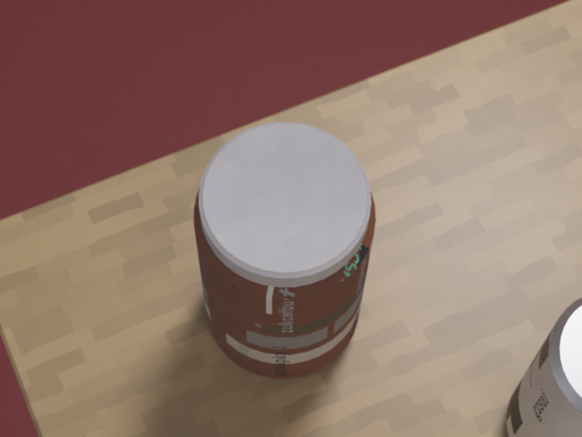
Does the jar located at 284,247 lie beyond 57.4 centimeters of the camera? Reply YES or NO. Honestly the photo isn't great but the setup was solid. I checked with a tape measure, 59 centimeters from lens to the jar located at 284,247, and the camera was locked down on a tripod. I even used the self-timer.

YES

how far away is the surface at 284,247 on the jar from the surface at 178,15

133.2 centimeters

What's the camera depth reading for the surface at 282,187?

60.3 centimeters

